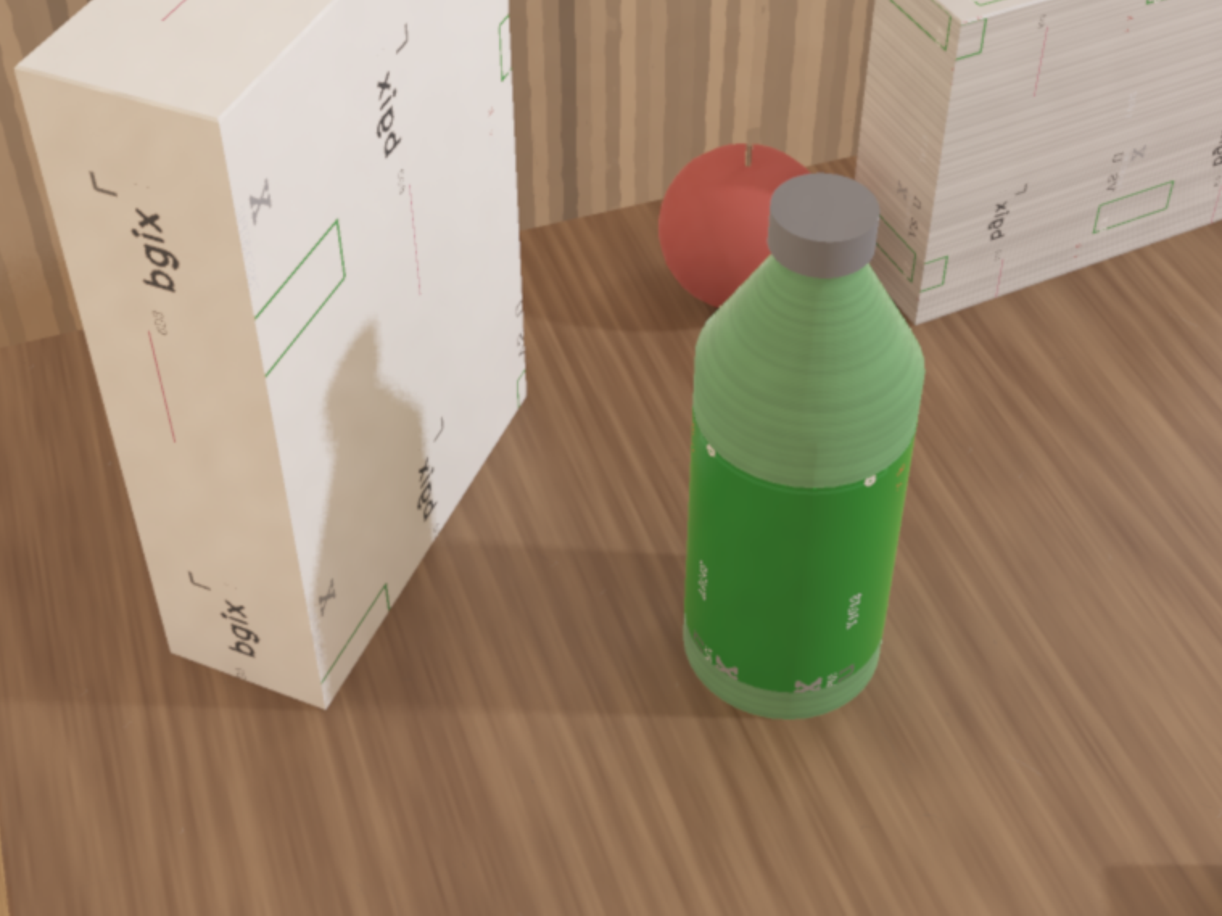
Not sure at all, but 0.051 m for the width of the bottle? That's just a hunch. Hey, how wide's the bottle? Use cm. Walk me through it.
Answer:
Depth: about 53.3 cm
Edges: (691, 441), (911, 451)
Apparent size = sqrt((911 - 691)^2 + (451 - 441)^2) = 220 px
Focal length: about 1790 px
Actual size = depth * apparent size / focal length = 53.3 * 220 / 1790 = 6.6 cm
